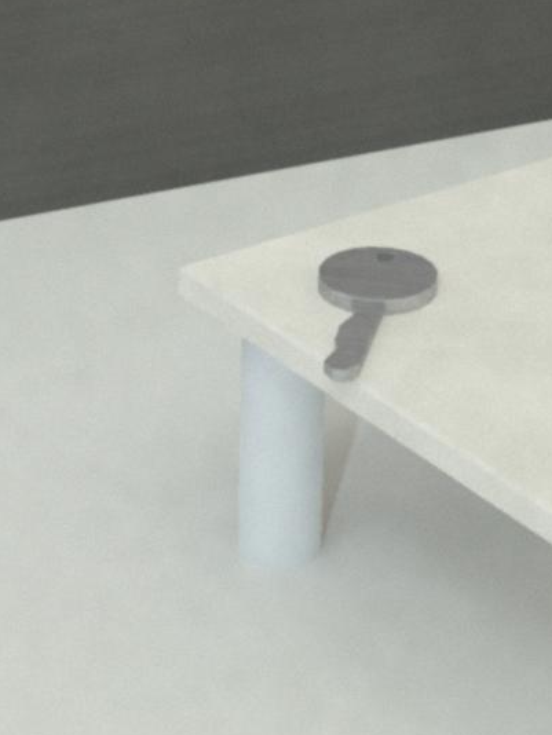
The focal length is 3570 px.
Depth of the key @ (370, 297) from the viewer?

73.9 centimetres.

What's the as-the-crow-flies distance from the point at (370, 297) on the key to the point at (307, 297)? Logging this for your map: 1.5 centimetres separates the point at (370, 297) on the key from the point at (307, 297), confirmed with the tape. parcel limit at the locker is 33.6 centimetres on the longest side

I get 1.5 centimetres.

